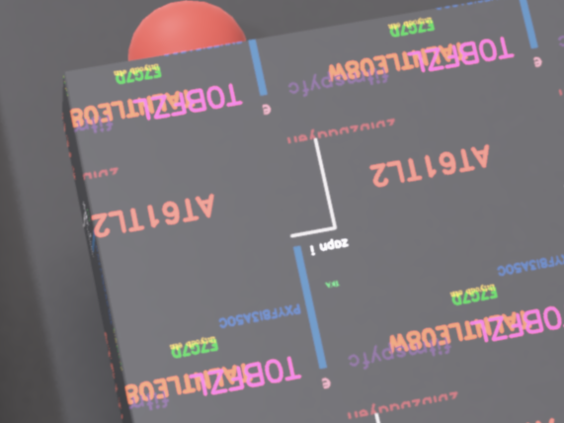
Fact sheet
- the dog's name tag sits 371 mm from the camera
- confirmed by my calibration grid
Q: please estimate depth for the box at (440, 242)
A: Around 981 mm.
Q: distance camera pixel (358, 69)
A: That's 997 mm.
